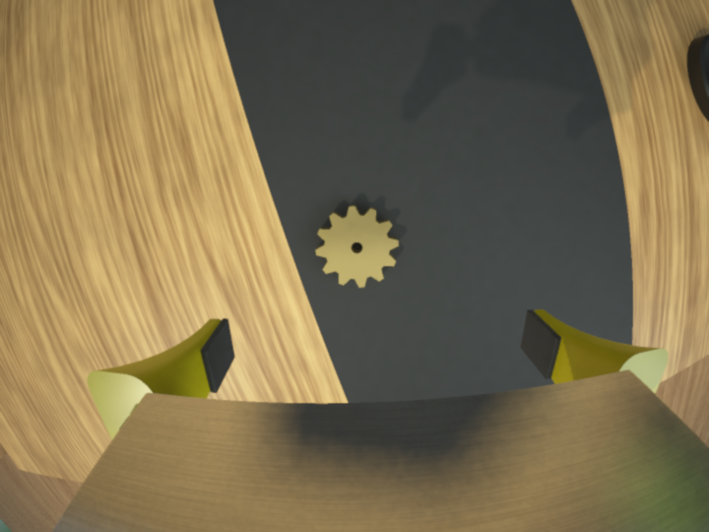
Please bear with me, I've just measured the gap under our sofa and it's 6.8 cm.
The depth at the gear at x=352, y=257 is 22.4 cm.
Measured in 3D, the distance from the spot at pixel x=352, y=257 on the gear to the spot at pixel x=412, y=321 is 6.4 cm.
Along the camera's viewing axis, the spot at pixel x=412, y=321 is 24.4 cm out.
